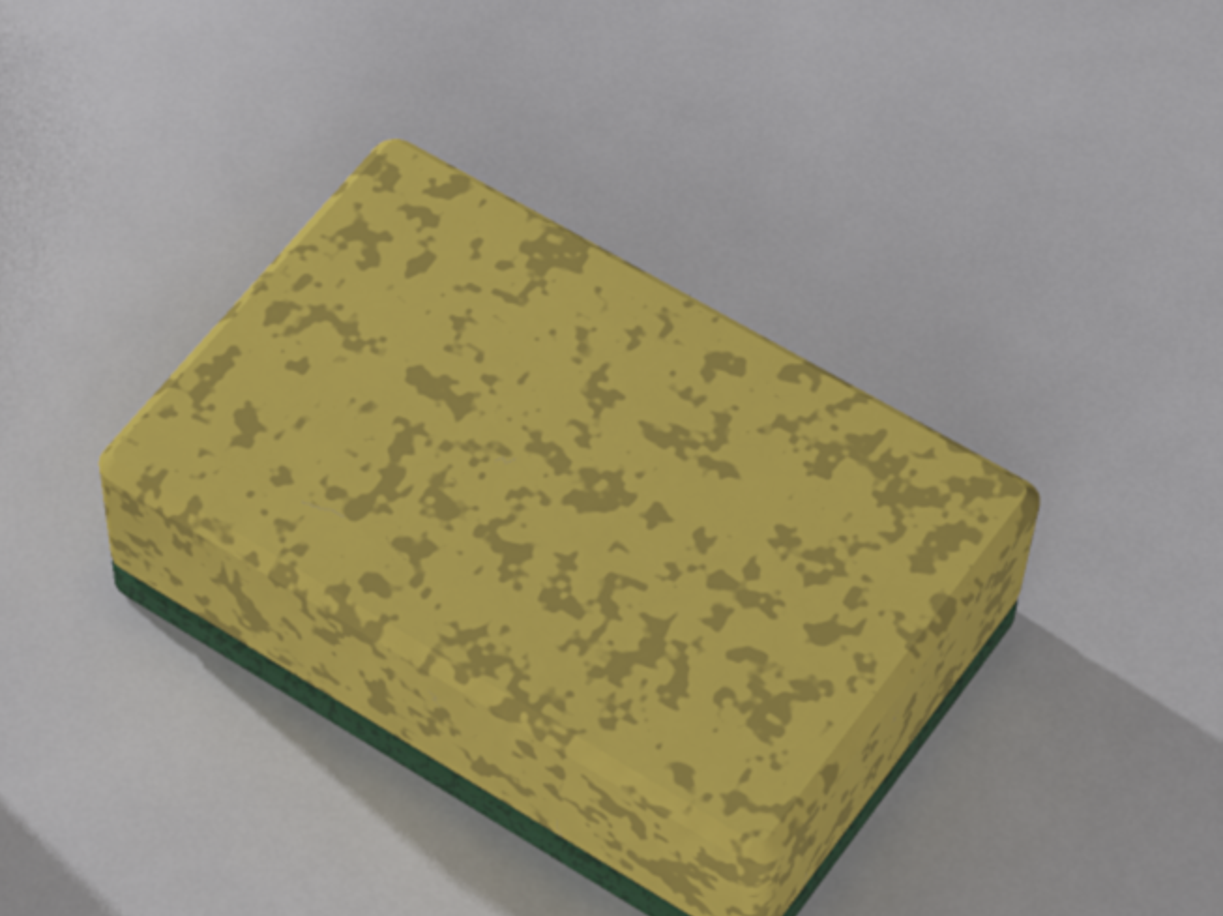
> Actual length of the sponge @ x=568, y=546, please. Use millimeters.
106
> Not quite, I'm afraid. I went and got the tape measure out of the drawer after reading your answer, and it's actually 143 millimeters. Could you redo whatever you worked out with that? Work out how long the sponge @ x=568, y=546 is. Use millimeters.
143
